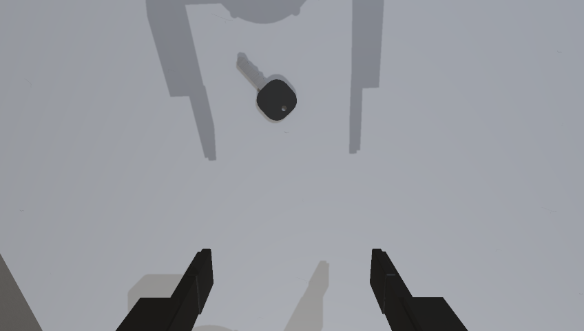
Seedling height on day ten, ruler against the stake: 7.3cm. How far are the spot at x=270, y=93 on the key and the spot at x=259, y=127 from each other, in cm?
2.7
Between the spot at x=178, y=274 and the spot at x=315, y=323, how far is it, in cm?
12.8
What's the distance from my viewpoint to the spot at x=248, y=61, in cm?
21.2
